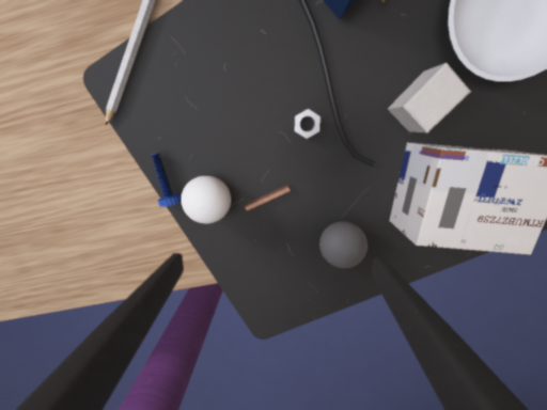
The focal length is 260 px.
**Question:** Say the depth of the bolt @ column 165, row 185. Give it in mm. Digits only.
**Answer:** 220

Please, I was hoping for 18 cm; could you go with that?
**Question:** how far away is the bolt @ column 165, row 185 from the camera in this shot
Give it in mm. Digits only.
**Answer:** 220

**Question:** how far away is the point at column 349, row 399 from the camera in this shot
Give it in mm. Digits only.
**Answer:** 1502

